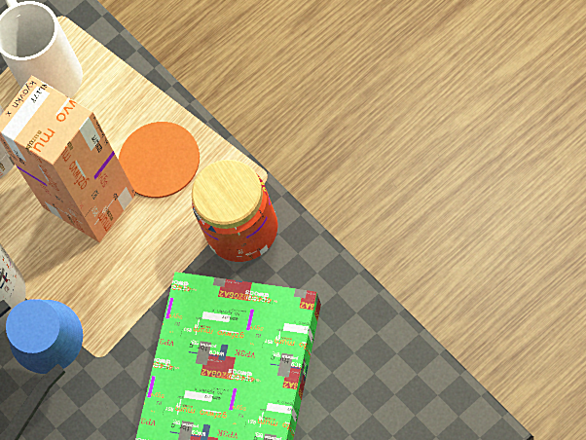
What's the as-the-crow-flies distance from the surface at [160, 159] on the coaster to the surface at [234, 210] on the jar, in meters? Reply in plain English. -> ~0.17 m
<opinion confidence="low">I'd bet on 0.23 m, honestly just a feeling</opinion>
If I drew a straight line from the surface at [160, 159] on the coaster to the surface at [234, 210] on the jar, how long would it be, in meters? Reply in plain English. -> Roughly 0.17 m.
